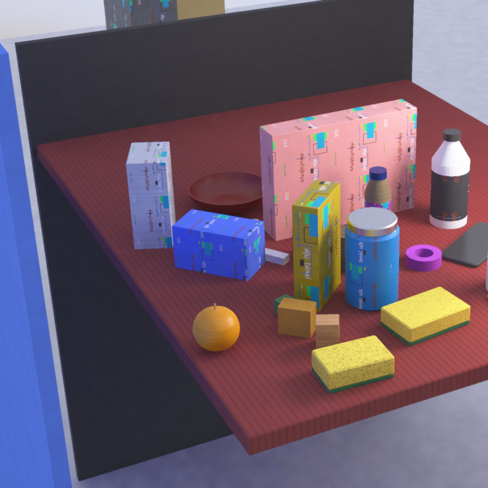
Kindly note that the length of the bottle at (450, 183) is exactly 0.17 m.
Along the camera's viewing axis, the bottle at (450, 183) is 1.84 m out.
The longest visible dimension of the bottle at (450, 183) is 0.17 m.
